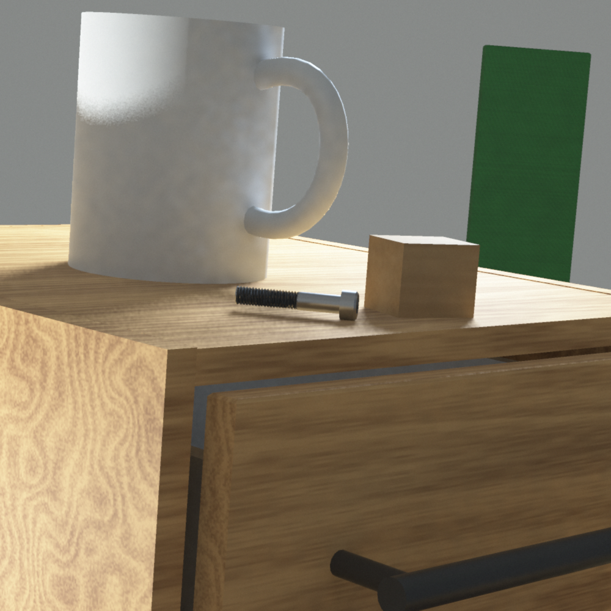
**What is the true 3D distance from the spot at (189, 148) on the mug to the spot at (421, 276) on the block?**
About 0.097 metres apart.

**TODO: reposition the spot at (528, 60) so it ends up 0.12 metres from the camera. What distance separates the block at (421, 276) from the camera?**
I'd say 0.537 metres.

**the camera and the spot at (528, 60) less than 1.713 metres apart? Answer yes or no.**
No.

